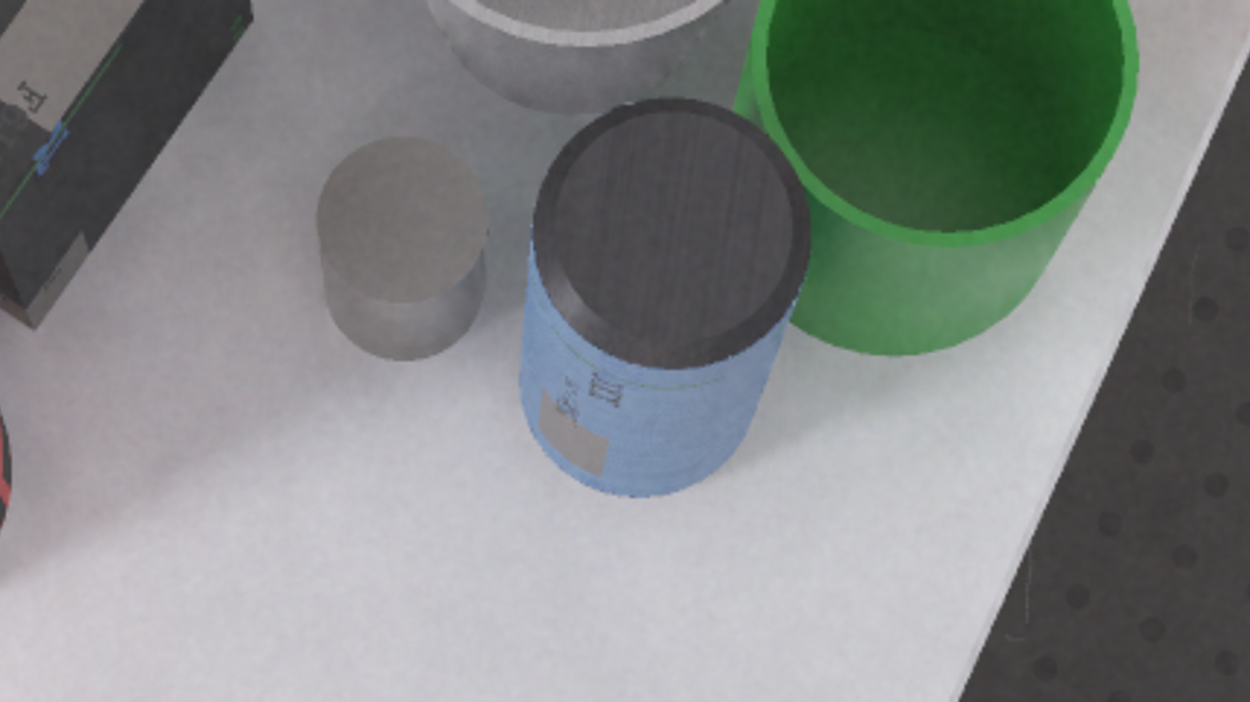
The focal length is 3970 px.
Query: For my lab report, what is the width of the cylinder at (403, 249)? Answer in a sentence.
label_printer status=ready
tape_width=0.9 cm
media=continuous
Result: I'd put it at 3.4 cm.
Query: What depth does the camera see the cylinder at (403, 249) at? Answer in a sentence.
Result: The depth is 83.2 cm.
